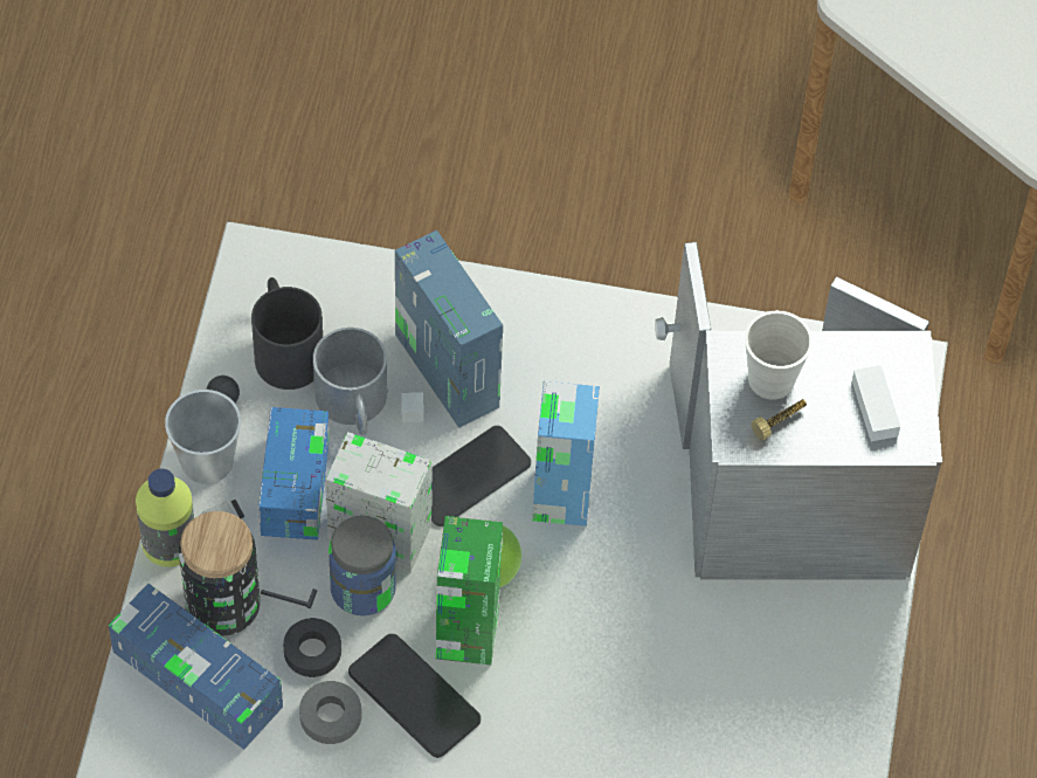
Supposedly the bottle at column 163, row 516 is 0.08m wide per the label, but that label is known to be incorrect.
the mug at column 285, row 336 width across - 0.08m.
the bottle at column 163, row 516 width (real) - 0.06m.
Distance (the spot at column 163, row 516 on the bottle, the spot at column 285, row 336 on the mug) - 0.35m.
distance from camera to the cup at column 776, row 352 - 3.74m.
